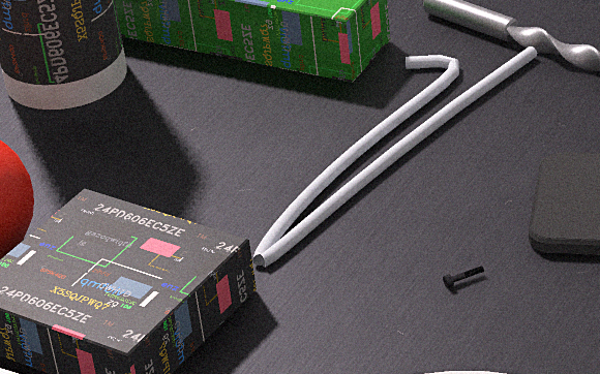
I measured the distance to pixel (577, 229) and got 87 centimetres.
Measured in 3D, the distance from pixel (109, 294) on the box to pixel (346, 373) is 10.6 centimetres.
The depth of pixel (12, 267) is 85.5 centimetres.
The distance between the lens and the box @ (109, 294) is 83.1 centimetres.
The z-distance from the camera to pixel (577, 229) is 87 centimetres.
